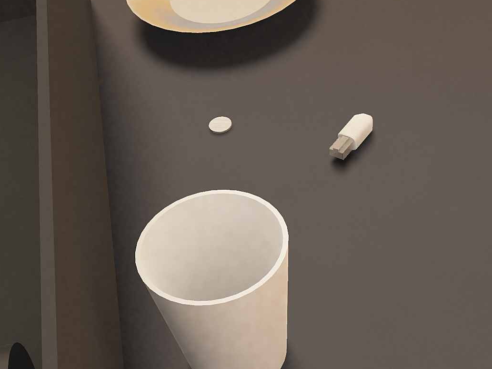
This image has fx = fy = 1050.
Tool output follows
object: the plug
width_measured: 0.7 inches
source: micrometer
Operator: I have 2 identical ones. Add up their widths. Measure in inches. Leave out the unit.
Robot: 1.4
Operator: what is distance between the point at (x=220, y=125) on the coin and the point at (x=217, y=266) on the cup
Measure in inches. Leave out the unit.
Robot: 7.8
